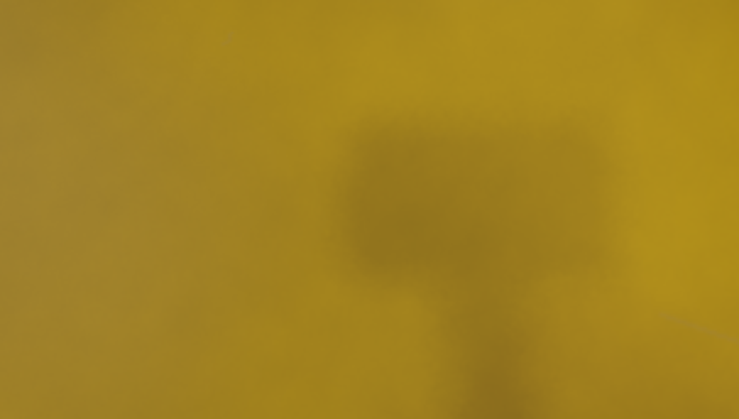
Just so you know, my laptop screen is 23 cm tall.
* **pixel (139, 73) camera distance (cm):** 16.6
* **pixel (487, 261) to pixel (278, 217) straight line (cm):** 4.3
